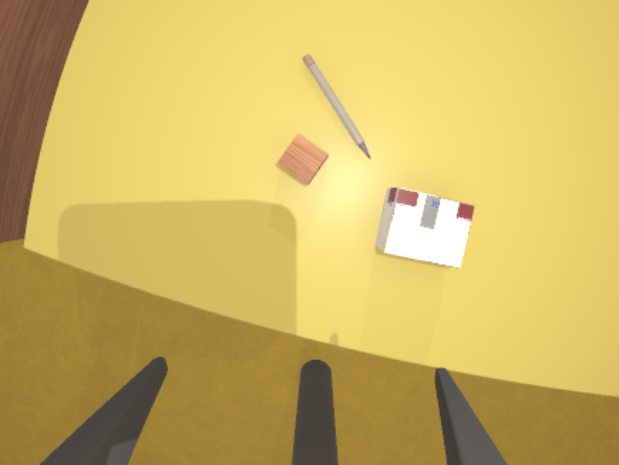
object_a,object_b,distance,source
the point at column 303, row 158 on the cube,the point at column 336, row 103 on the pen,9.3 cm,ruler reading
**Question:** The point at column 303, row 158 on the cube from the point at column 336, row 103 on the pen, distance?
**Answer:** The point at column 303, row 158 on the cube and the point at column 336, row 103 on the pen are 9.3 cm apart.

